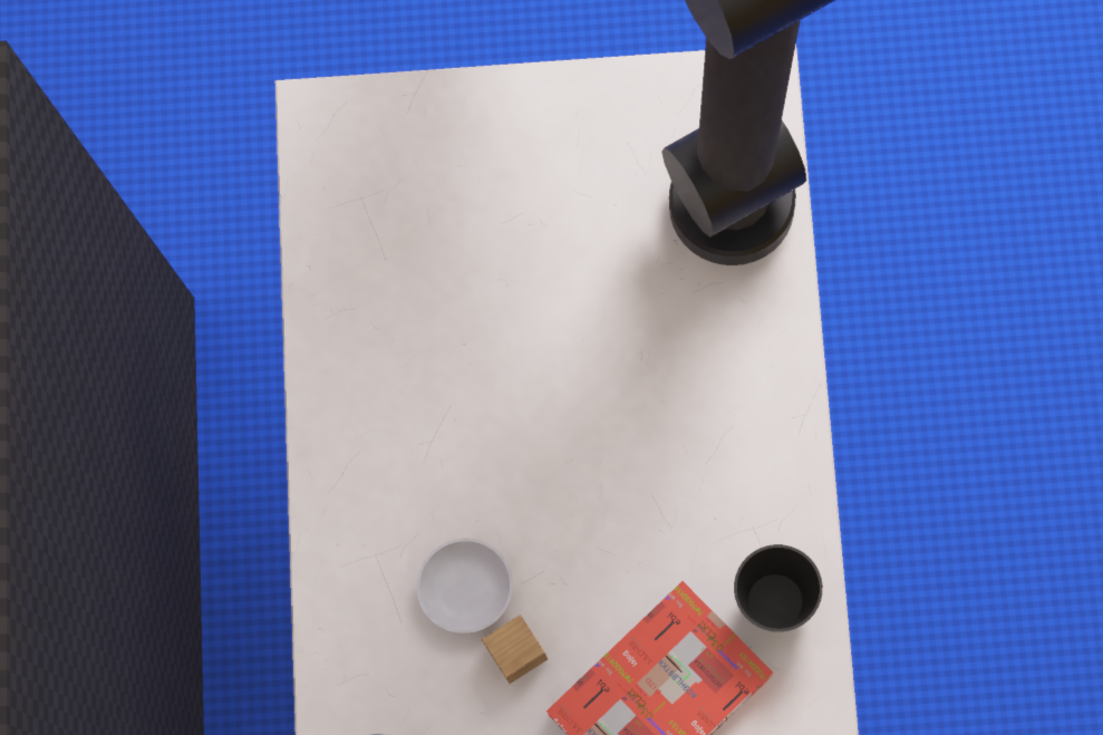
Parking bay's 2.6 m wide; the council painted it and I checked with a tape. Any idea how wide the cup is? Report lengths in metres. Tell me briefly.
Something like 0.08 m.
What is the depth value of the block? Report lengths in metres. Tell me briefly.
Its depth is about 2 m.
